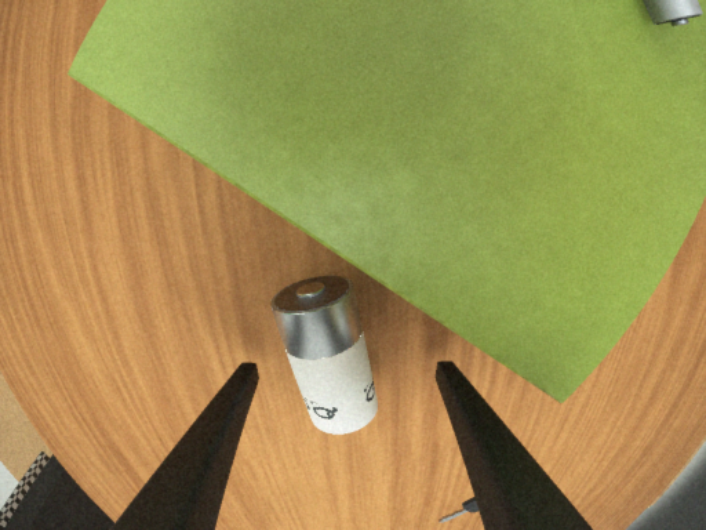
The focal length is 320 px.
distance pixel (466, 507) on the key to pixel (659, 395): 16.9 cm
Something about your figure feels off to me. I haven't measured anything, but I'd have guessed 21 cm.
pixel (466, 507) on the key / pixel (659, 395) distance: 16.9 cm
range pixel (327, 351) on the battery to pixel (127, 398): 12.5 cm
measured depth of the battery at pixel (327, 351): 8.9 cm
